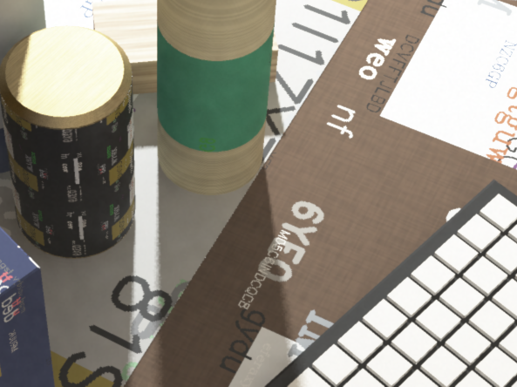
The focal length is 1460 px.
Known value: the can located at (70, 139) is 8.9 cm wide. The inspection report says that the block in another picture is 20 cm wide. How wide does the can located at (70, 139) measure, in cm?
8.9
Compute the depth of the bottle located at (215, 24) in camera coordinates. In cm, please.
98.1
